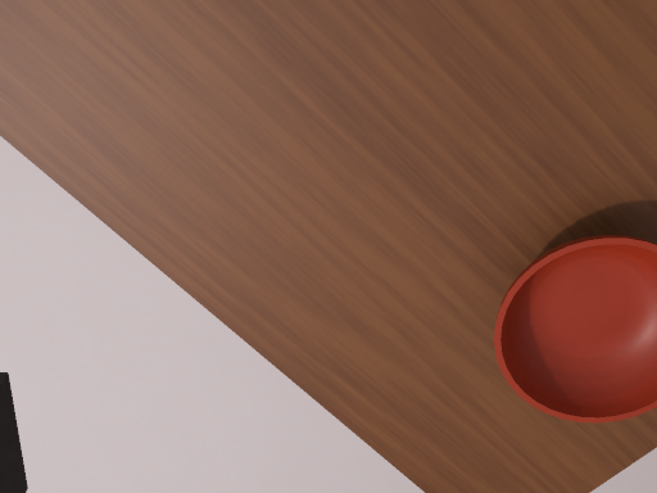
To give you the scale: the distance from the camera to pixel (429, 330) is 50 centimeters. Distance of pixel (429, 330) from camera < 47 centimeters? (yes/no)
no
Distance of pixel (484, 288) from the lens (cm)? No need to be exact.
49 centimeters
